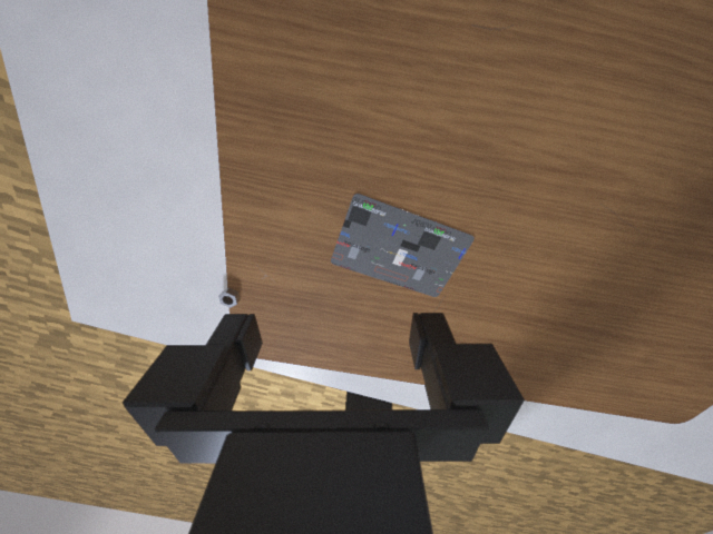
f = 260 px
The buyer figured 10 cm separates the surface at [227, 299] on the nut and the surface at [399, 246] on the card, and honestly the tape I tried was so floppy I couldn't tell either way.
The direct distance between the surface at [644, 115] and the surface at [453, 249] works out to 12 cm.
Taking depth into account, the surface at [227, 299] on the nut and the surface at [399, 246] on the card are 14 cm apart.
